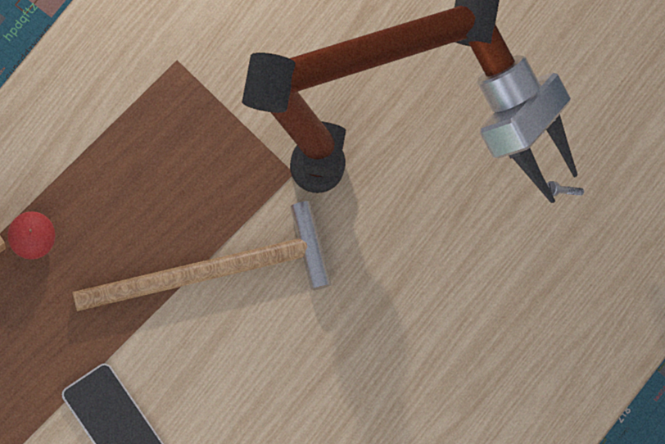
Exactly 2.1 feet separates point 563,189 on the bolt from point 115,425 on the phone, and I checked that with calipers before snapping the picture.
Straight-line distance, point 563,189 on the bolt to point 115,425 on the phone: 2.1 feet.
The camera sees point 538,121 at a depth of 14.8 feet.
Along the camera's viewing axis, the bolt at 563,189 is 15 feet out.
